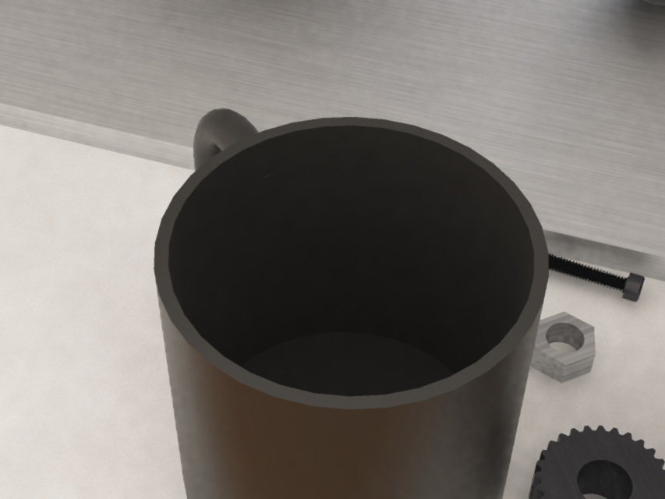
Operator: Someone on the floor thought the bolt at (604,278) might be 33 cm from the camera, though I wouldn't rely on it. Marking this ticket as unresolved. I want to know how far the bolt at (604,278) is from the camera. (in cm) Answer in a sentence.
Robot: Measured from the camera, the bolt at (604,278) is 35.9 cm away.
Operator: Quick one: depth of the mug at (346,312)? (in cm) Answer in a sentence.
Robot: The mug at (346,312) sits 34 cm from the camera.
